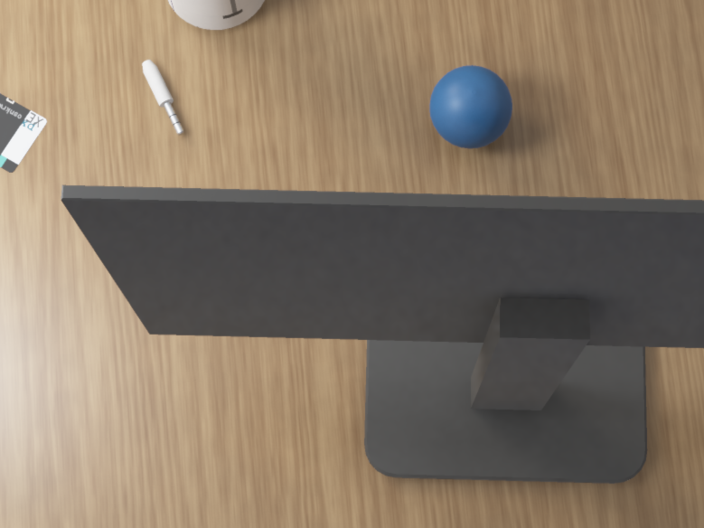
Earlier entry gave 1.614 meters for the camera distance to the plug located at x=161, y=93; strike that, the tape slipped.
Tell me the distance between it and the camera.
1.26 meters
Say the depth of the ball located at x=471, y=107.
1.199 meters
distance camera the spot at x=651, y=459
1.192 meters
